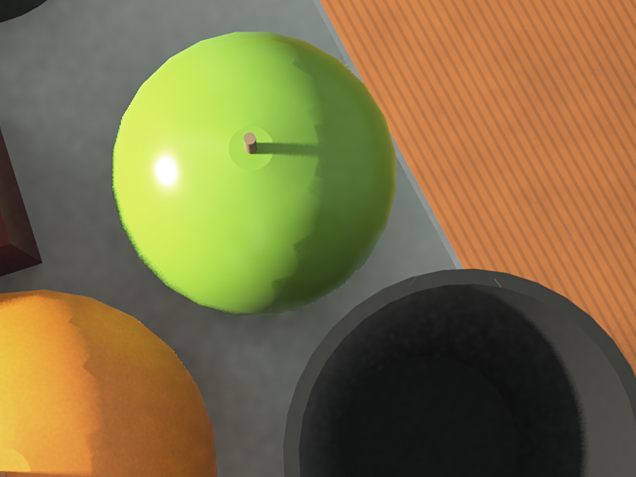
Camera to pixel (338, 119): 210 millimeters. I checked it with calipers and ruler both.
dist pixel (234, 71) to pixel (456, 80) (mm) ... 711
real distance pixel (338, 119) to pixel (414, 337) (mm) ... 41
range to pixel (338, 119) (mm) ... 210
